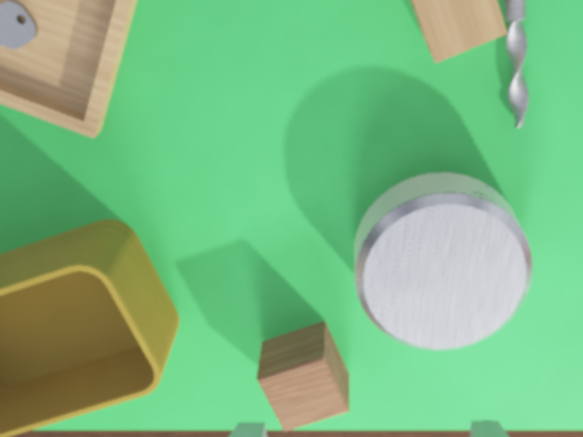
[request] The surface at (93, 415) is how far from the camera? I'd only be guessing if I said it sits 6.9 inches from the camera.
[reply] 17.6 inches
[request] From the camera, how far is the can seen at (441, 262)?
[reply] 14.1 inches
